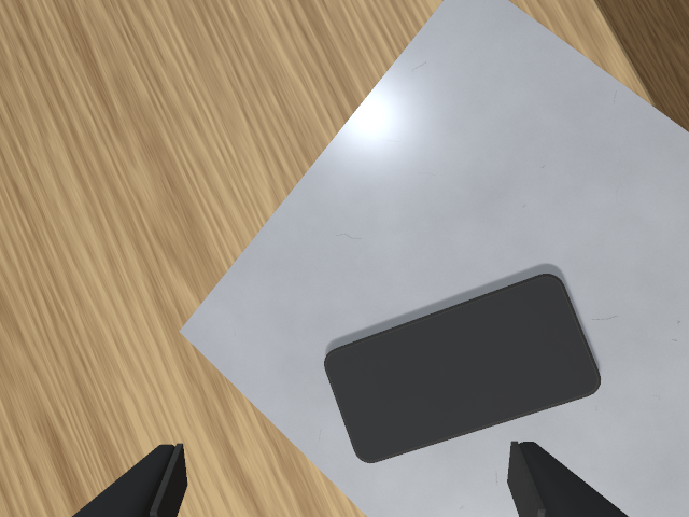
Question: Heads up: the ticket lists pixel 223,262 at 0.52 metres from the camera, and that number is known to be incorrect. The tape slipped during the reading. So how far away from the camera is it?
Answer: ~0.4 metres.

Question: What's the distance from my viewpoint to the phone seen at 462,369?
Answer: ~0.36 metres.

